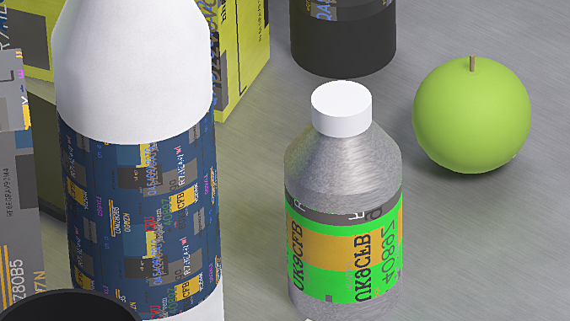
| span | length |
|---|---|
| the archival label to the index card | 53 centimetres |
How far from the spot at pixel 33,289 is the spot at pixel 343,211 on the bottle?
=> 16 centimetres
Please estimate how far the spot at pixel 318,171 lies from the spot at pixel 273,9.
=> 29 centimetres
